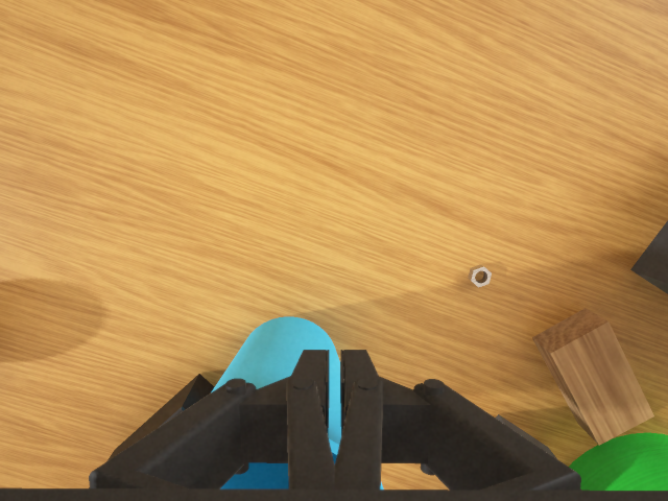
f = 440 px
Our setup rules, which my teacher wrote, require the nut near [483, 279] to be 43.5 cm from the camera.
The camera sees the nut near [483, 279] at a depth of 22.8 cm.
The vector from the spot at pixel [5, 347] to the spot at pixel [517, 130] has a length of 28 cm.
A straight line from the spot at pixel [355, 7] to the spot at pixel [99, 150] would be 13.6 cm long.
